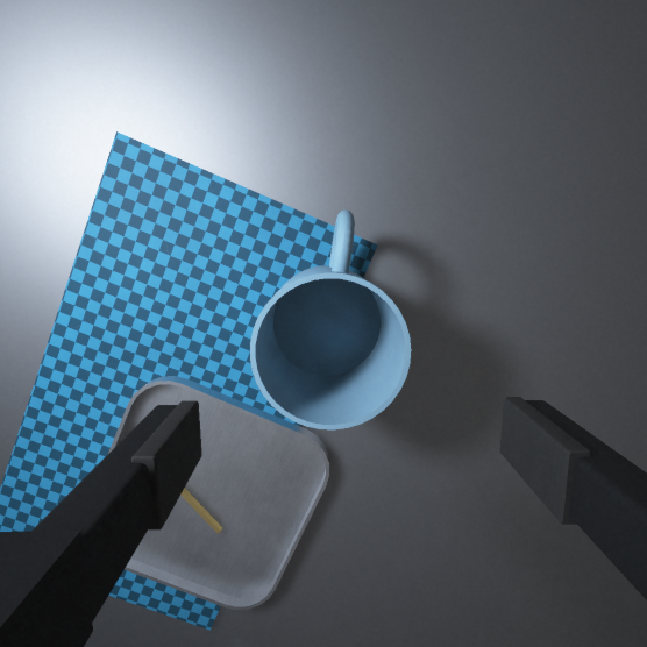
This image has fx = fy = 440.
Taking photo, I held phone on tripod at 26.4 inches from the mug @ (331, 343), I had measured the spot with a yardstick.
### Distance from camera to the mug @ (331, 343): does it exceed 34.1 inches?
No

